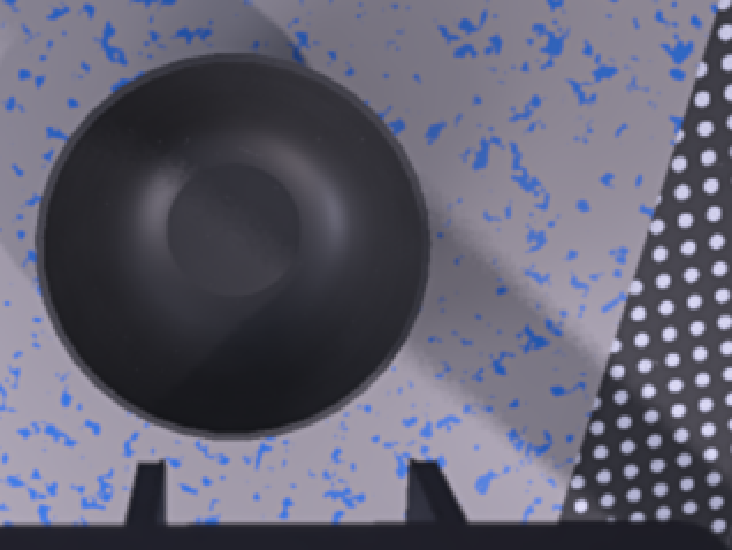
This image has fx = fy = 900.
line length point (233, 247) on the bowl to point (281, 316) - 4 centimeters.
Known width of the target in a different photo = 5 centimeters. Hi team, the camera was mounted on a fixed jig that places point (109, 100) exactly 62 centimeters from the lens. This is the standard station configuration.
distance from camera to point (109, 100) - 62 centimeters.
